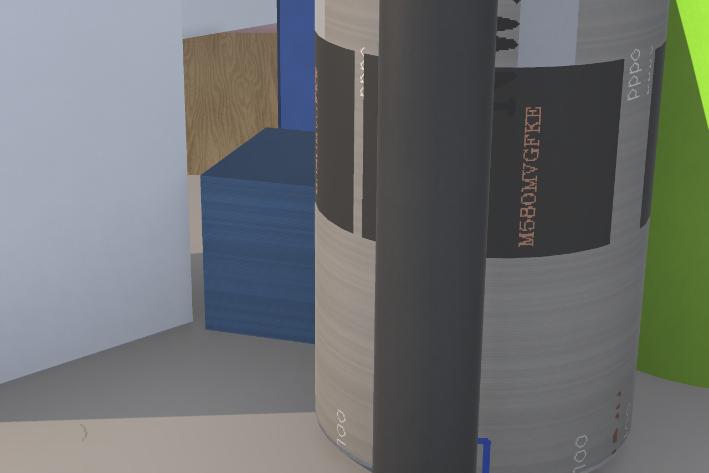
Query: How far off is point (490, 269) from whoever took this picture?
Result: Approximately 9.1 in.
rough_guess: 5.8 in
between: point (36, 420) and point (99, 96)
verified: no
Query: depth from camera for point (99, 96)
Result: That's 11.5 in.
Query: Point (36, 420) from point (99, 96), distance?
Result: It's about 2.8 in.
